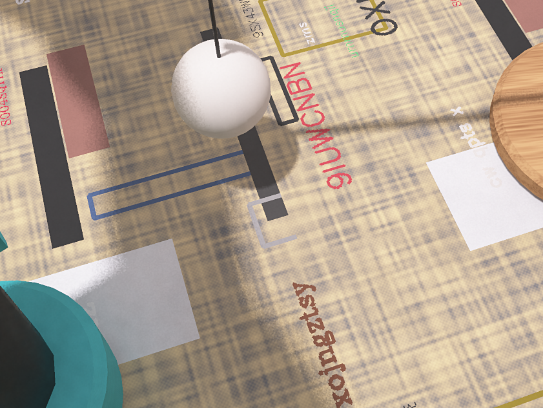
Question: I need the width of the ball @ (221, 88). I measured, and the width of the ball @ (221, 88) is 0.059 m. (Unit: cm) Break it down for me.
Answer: Actual span = 5.9 cm, as given
There's nothing to calculate: the width is 5.9 cm.
